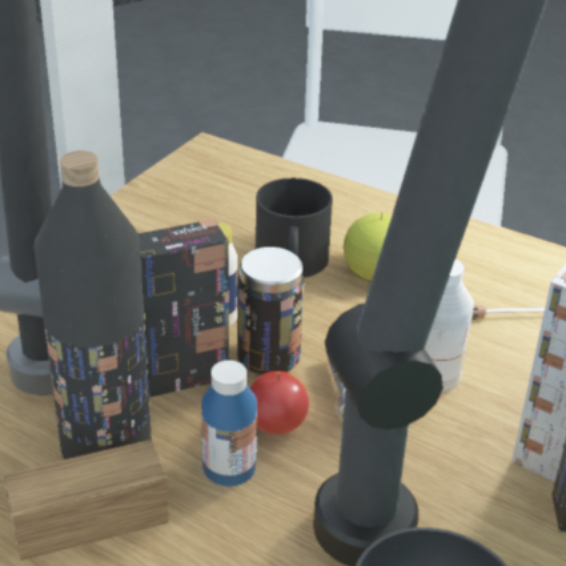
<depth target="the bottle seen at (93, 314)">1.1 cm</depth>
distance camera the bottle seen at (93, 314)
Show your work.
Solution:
1.1 cm can't be right, so I'll go by the picture.
Real span: about 8.3 cm
Endpoints: (43, 308), (142, 296)
Span in the image = sqrt((142 - 43)^2 + (308 - 296)^2) = 100 px
Focal length: about 1020 px
Distance from the camera = focal length * real span / span in the image = 1020 * 8.3 / 100 = 84.7 cm
